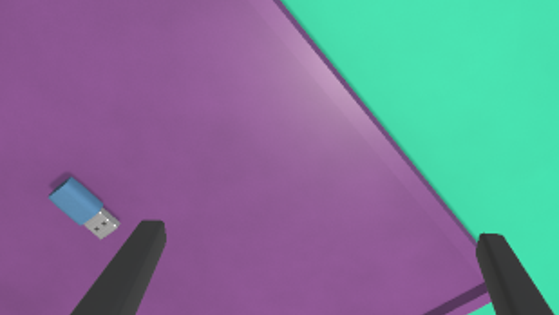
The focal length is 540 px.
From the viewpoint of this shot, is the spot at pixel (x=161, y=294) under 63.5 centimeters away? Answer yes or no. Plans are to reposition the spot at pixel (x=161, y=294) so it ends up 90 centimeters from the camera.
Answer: yes
